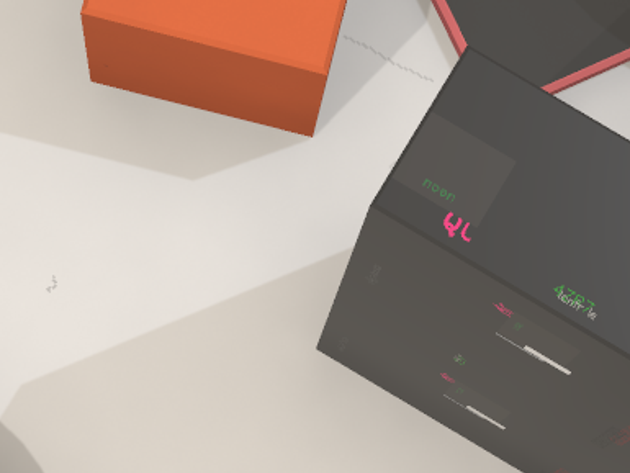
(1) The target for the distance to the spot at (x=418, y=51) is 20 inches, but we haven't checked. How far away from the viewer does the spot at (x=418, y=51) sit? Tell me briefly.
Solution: Relative to the camera, the spot at (x=418, y=51) sits at a depth of 23.6 inches.
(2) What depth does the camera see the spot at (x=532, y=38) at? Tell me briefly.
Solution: The distance from the camera to the spot at (x=532, y=38) is 23.4 inches.
